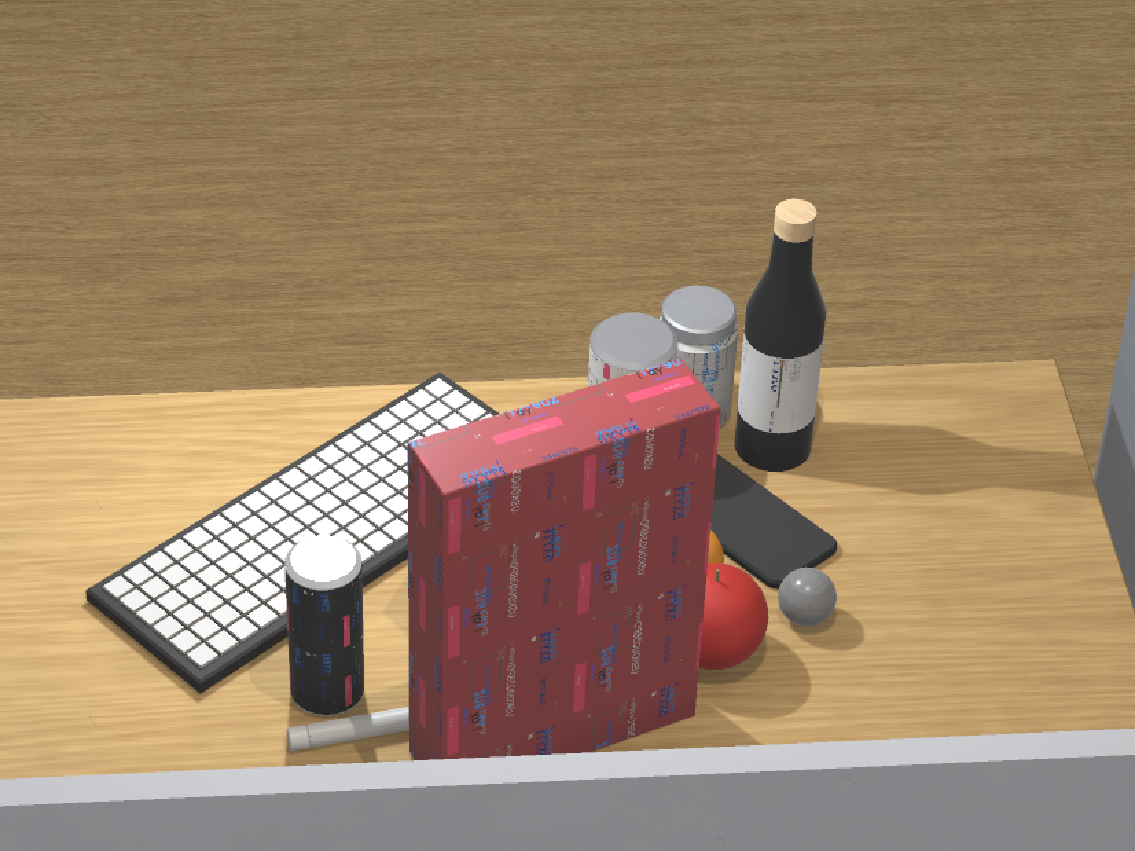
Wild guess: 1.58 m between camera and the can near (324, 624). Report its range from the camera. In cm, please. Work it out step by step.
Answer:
Real size ≈ 5.1 cm
Edge pixels: (287, 625), (361, 624)
Apparent size = √((361 − 287)² + (625 − 624)²) = 74 px
Focal length ≈ 3140 px
Depth = focal length × real size ÷ apparent size = 3140 × 5.1 ÷ 74 = 216.4 cm
